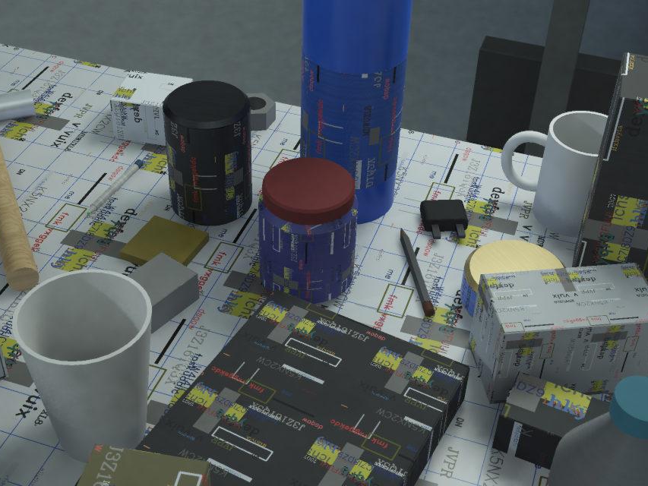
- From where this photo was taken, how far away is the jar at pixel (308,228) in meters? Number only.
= 0.756
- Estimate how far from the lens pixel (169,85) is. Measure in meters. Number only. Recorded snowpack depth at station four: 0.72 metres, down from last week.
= 0.978
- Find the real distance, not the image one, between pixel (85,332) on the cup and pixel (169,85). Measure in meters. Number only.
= 0.361
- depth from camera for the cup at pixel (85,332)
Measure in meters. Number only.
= 0.69
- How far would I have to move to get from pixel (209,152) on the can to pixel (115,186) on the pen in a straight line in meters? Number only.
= 0.131
